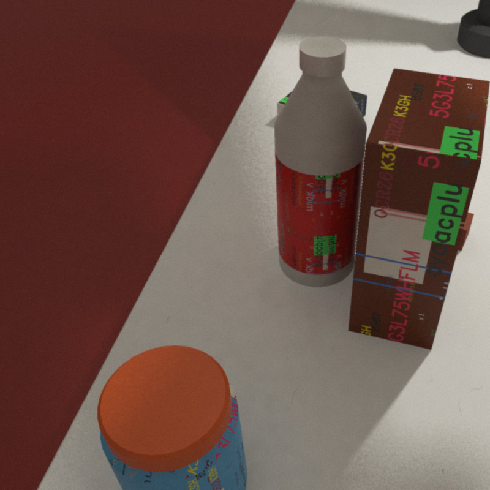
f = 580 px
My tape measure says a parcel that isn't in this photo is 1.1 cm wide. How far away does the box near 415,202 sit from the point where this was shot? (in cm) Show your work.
Actual size: about 6.3 cm
Edges: (360, 201), (466, 216)
Size in the image = sqrt((466 - 360)^2 + (216 - 201)^2) = 107 px
Distance from the camera = focal length * actual size / size in the image = 580 * 6.3 / 107 = 34.1 cm
